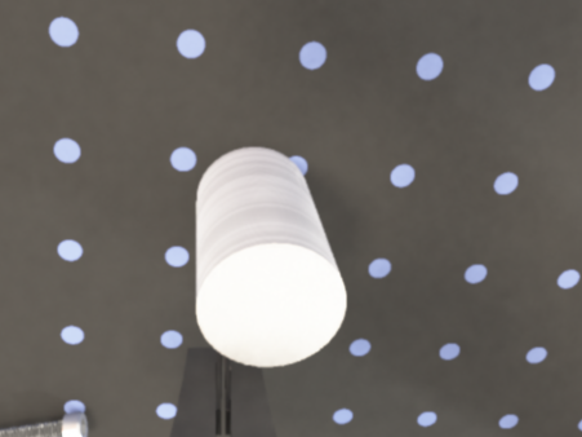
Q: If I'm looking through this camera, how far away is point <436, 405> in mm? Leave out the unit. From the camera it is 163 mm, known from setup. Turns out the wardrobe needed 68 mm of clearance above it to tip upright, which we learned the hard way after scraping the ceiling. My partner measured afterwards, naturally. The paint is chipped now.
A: 163
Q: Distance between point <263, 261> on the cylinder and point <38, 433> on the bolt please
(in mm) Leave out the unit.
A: 91
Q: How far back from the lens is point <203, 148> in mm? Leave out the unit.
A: 121
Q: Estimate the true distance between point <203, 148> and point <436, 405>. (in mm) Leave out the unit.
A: 93
